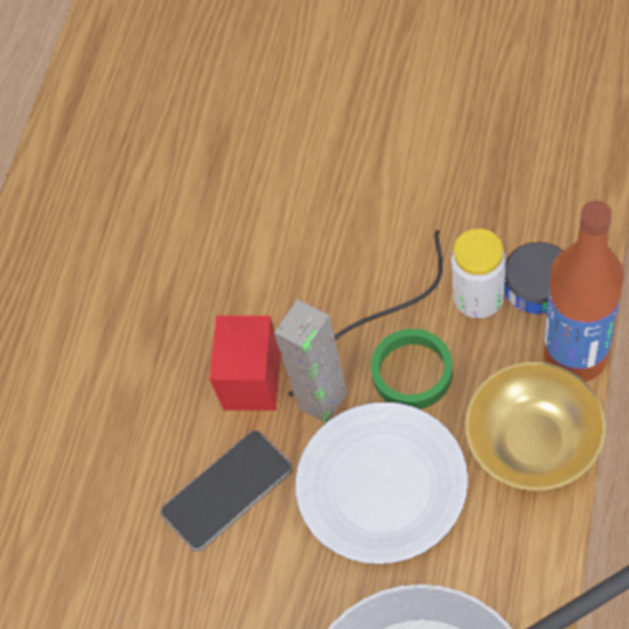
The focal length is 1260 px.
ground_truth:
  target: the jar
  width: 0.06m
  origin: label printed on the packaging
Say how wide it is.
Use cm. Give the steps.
Physical size ≈ 6.0 cm (from the question)
There's nothing to calculate: the width is 6.0 cm.
